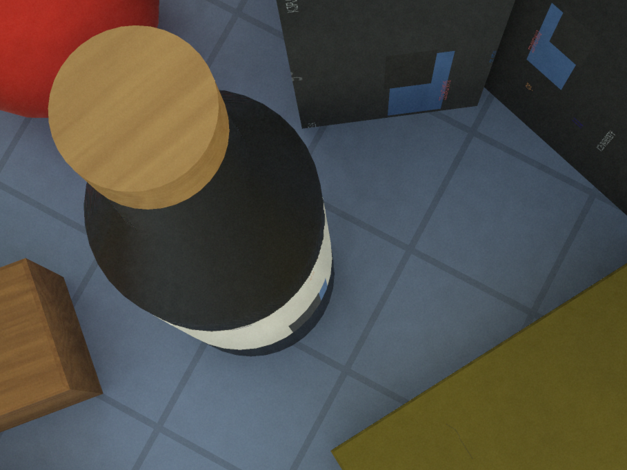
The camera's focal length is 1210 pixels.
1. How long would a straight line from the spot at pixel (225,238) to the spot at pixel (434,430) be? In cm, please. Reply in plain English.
Close to 14.9cm.
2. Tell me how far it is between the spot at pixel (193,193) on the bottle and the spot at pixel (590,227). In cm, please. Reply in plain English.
Roughly 24.5cm in a straight line.
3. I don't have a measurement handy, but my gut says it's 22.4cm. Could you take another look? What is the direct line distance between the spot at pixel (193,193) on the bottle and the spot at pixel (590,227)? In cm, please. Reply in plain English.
Straight line: 24.5cm.
